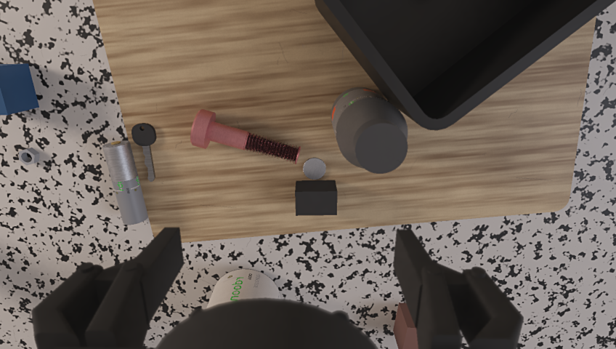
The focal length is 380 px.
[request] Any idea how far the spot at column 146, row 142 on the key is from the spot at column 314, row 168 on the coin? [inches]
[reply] about 5.7 inches
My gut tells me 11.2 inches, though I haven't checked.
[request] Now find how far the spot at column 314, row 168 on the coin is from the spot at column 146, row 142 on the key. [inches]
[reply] about 5.7 inches
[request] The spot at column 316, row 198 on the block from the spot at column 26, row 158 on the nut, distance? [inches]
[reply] about 9.9 inches
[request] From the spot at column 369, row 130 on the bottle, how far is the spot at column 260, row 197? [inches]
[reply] about 6.2 inches
